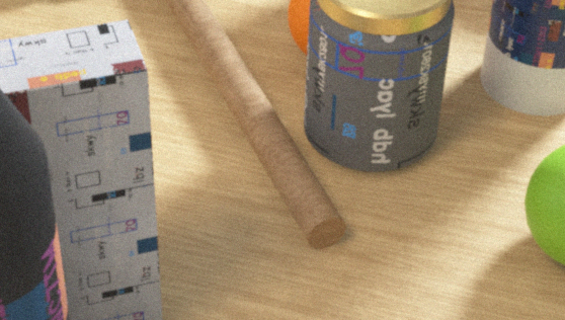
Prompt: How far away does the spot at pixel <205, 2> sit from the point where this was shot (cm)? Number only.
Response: 89

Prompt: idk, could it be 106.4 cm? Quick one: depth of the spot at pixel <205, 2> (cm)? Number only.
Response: 89

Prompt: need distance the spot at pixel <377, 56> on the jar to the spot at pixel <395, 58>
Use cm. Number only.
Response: 1.1

